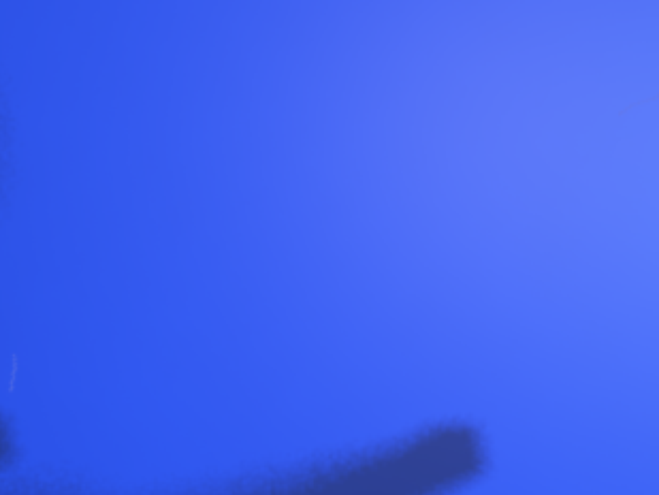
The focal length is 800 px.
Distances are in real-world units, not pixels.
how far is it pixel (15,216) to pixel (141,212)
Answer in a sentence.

The 3D distance between pixel (15,216) and pixel (141,212) comes to 2.8cm.

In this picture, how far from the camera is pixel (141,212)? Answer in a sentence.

Pixel (141,212) sits 17.6cm from the camera.

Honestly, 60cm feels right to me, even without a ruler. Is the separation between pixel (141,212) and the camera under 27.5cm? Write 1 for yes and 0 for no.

1

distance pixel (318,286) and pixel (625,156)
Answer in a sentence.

The vector from pixel (318,286) to pixel (625,156) has a length of 6.8cm.

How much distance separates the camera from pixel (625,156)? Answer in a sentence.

The z-distance from the camera to pixel (625,156) is 15.8cm.

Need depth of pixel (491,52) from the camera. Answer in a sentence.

Pixel (491,52) sits 16.1cm from the camera.

